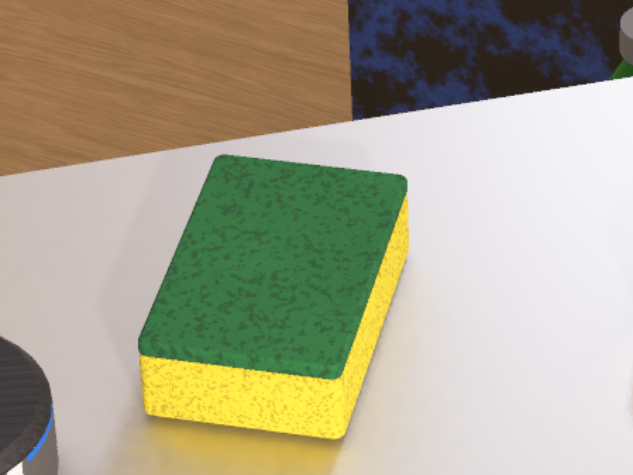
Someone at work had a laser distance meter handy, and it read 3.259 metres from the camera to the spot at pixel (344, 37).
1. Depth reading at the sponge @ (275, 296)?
It's 1.213 metres away.
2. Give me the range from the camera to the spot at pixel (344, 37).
3.259 metres from the camera.
